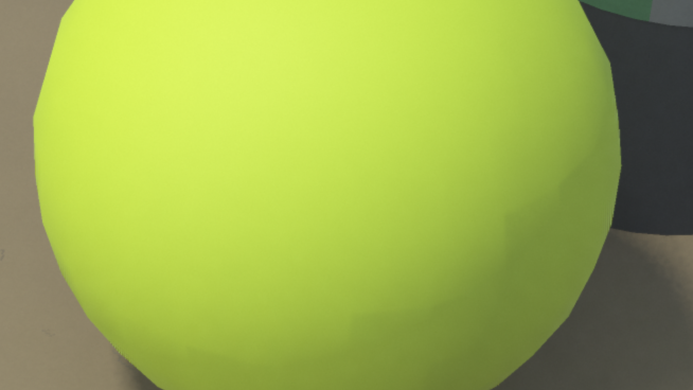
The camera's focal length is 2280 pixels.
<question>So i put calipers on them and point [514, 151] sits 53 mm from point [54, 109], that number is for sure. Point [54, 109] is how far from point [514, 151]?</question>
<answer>53 mm.</answer>
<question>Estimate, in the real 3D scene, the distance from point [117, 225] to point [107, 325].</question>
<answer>18 mm.</answer>
